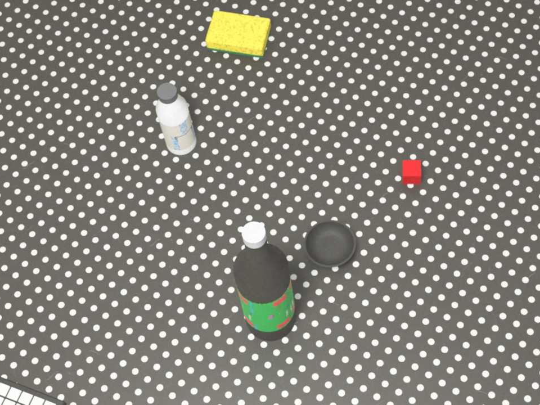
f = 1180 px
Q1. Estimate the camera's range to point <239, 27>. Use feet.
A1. 6.5

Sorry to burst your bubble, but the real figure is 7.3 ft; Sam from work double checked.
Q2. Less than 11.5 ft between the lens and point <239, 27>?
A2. Yes

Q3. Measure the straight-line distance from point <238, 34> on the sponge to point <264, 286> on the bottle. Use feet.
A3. 2.1

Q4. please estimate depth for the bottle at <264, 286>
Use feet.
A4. 5.8

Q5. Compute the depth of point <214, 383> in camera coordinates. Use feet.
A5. 6.4

